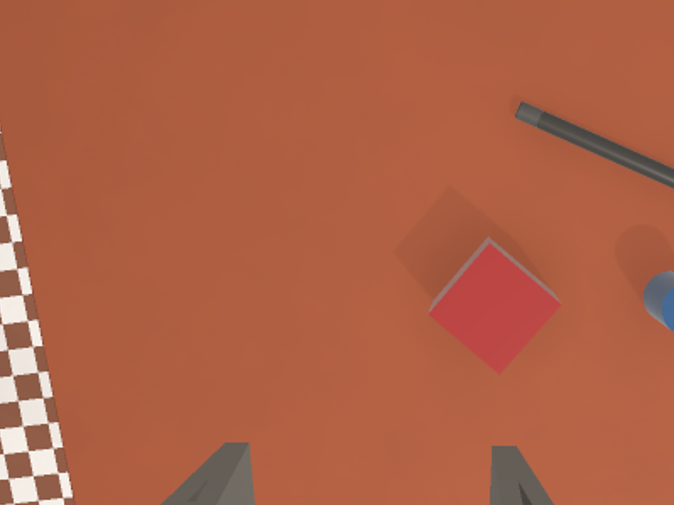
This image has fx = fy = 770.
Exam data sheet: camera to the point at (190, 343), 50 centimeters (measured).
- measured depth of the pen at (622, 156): 43.1 centimeters
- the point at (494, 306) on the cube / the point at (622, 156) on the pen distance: 11.9 centimeters
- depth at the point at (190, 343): 50 centimeters
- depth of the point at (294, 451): 49.4 centimeters
